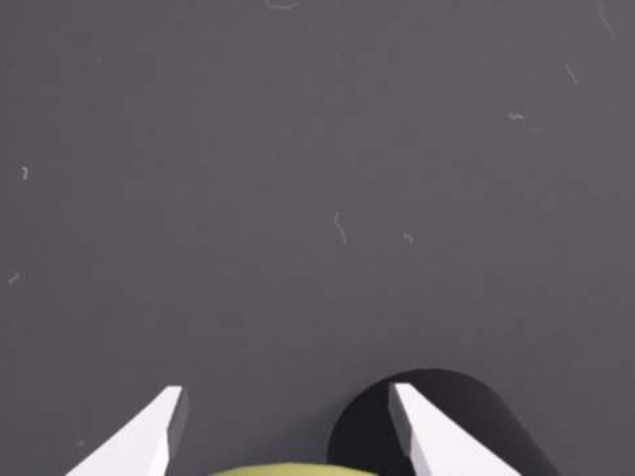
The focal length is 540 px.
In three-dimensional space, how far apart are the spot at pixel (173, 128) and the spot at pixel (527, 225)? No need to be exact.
12 cm
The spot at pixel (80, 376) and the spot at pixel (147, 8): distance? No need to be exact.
12 cm
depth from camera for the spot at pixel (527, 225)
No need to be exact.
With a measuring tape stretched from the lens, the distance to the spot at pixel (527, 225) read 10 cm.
10 cm
